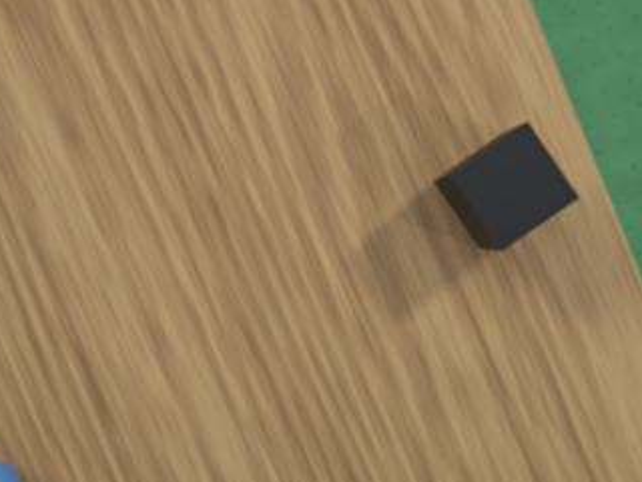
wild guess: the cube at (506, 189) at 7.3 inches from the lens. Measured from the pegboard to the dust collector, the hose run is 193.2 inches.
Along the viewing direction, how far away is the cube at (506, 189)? 10 inches or so.
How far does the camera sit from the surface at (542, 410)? It's 11.4 inches away.
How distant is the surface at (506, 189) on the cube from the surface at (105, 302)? Just about 6.6 inches.
